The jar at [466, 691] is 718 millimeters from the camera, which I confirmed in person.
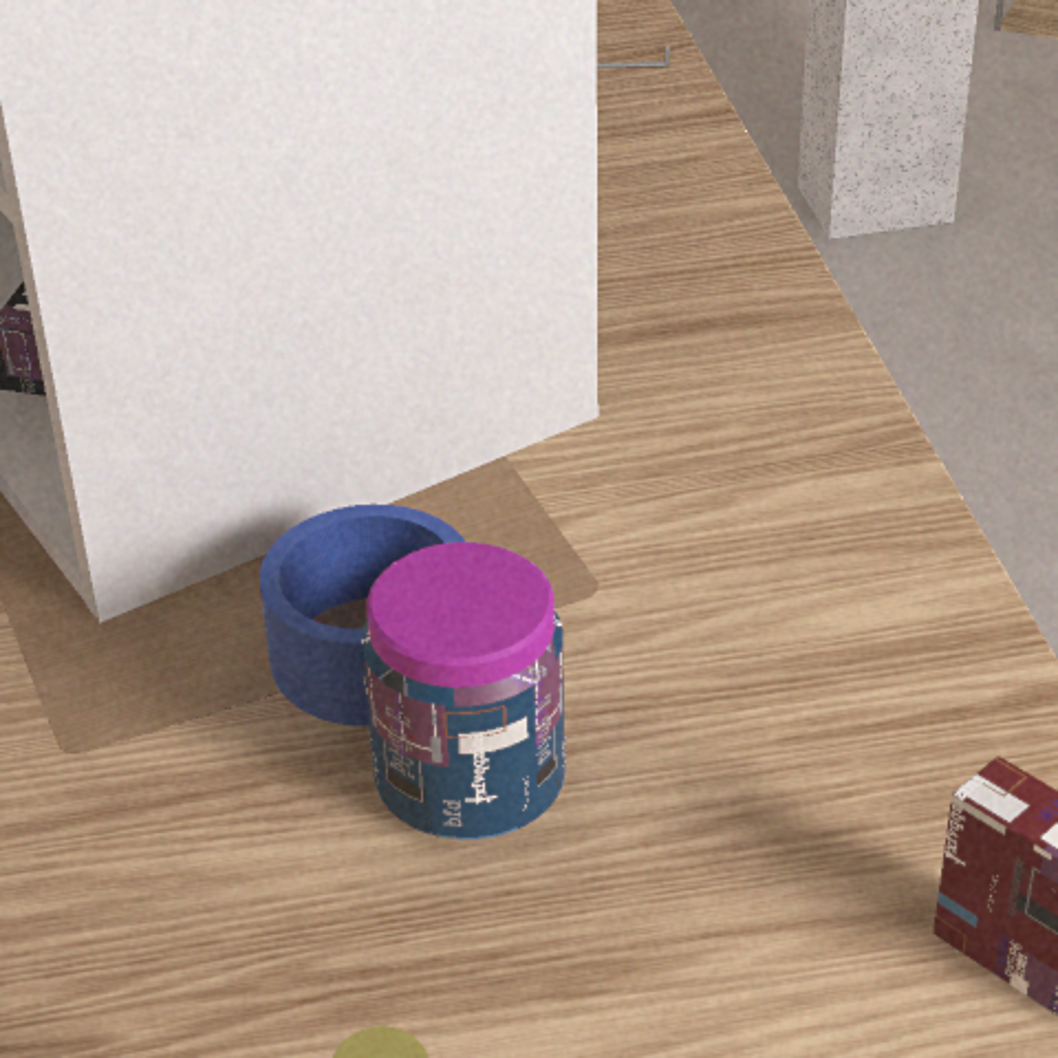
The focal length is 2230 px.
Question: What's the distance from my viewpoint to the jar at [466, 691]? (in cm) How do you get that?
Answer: Depth ≈ 71.8 cm (your figure)
So the depth is 71.8 cm.
